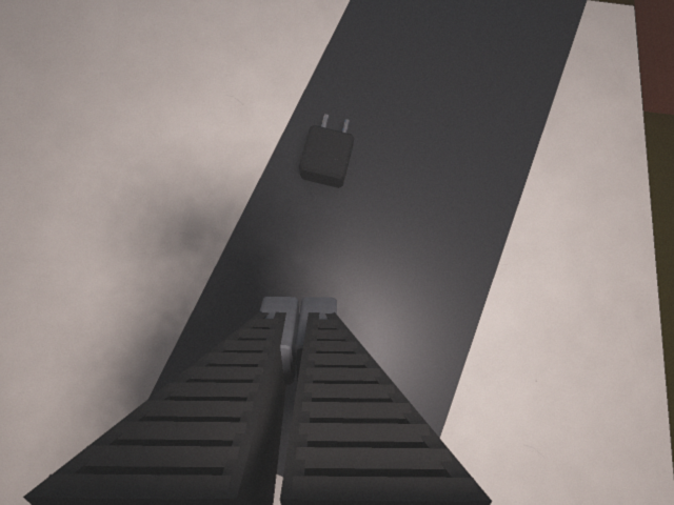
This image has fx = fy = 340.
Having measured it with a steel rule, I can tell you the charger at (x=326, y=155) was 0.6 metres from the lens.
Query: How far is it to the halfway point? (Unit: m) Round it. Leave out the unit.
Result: 0.3
